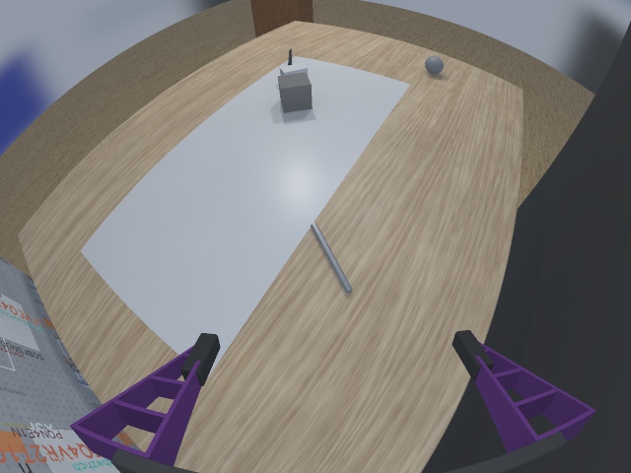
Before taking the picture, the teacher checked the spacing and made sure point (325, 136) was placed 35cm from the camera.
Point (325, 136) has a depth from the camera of 35cm.
